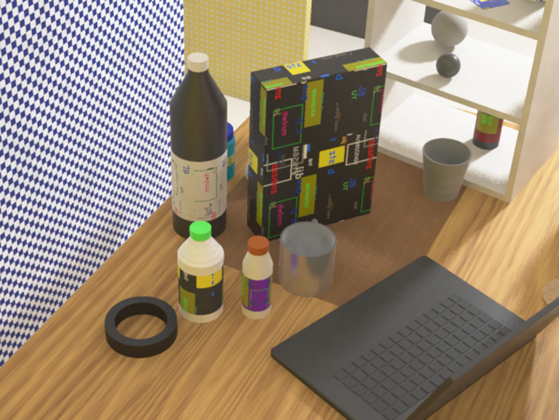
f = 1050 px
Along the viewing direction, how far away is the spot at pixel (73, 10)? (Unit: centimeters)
186cm.
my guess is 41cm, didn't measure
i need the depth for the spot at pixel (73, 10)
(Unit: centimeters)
186cm.
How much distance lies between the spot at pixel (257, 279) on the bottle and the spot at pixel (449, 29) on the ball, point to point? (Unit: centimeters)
64cm.
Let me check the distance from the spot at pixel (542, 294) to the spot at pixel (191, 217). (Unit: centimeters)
56cm.
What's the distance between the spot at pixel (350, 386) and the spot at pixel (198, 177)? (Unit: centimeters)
41cm.
